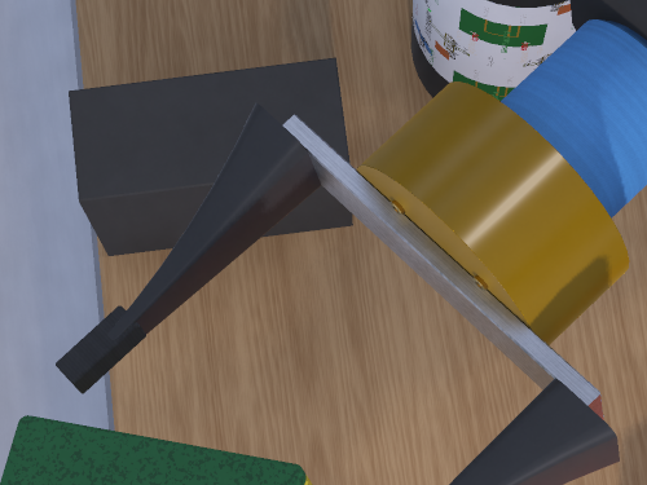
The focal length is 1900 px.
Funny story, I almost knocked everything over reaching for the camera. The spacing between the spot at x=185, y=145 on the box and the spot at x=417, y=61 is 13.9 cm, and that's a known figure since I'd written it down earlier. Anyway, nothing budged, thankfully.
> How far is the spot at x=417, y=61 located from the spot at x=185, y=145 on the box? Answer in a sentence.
I get 13.9 cm.
